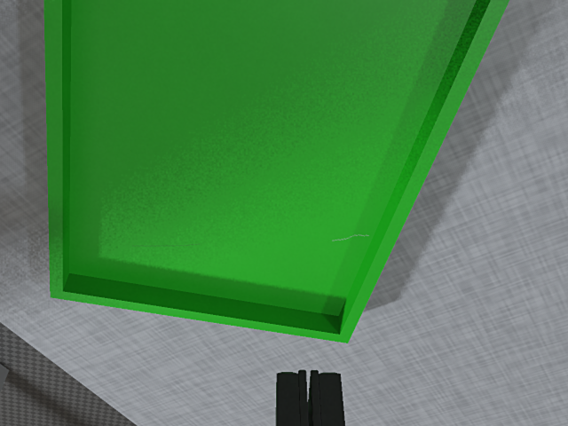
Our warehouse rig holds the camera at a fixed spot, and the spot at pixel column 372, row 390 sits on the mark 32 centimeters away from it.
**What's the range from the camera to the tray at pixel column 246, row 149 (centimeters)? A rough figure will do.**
22 centimeters

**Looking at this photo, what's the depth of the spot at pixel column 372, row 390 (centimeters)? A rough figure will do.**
32 centimeters

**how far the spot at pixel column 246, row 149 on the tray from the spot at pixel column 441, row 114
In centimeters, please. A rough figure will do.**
7 centimeters

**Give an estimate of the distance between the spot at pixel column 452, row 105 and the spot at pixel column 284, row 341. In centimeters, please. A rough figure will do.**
14 centimeters

